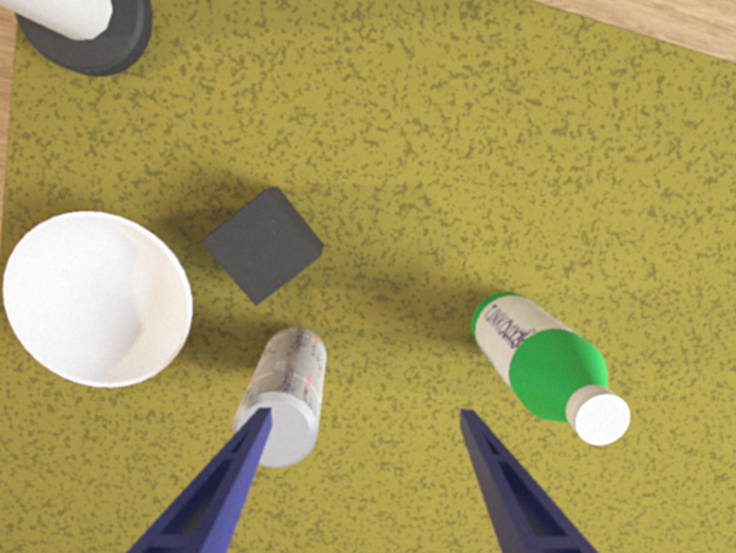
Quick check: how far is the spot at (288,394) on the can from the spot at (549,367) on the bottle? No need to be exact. Roughly 0.16 metres.
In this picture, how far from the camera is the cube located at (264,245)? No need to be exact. Roughly 0.34 metres.
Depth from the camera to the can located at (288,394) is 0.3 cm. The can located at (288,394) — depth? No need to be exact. I think there's been a mix-up: it looks like 0.3 metres, not 0.3 cm.
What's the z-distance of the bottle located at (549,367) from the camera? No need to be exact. Roughly 0.29 metres.
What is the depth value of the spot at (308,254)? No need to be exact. Roughly 0.35 metres.
